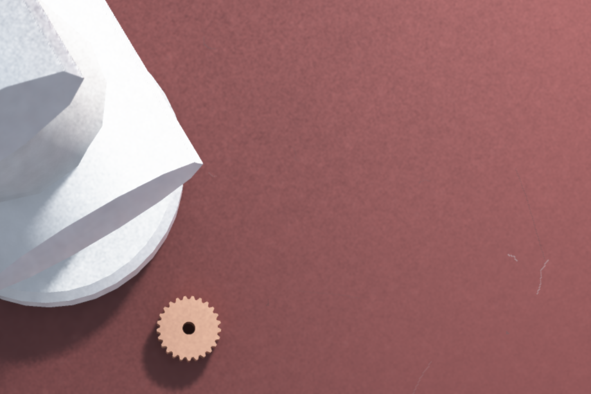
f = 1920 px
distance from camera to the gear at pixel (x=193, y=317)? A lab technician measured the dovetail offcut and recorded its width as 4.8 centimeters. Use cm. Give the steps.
Real size ≈ 2.7 cm
Edge pixels: (157, 329), (220, 329)
Size in the image = 220 − 157 = 63 px
Depth = focal length × real size / size in the image = 1920 × 2.7 / 63 = 82.3 cm
